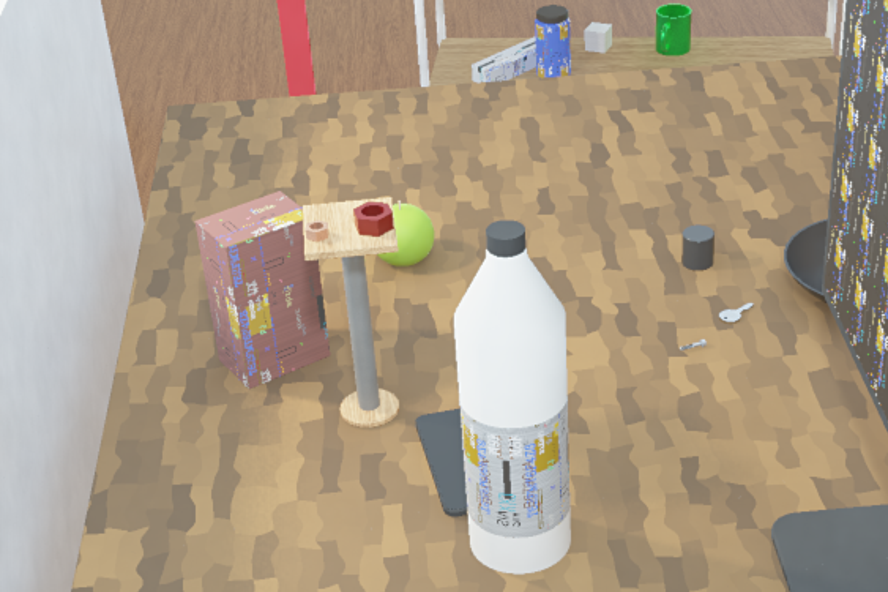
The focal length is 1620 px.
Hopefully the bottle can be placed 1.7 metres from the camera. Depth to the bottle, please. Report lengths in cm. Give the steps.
Actual size ~ 8.6 cm
Edges: (459, 397), (567, 394)
Apparent size = sqrt((567 - 459)**2 + (397 - 394)**2) = 108 px
Distance = focal length * actual size / apparent size = 1620 * 8.6 / 108 = 129.0 cm
